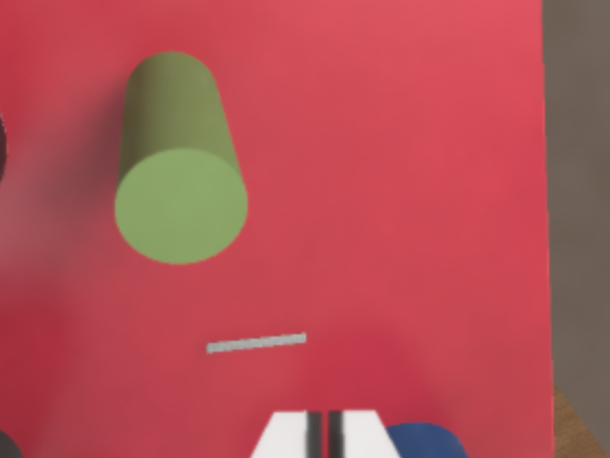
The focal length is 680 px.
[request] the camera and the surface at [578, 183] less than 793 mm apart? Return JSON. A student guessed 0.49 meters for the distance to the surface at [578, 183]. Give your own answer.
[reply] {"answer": false}
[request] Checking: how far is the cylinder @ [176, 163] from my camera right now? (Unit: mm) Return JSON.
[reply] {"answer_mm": 153}
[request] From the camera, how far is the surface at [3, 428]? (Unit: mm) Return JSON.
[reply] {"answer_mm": 281}
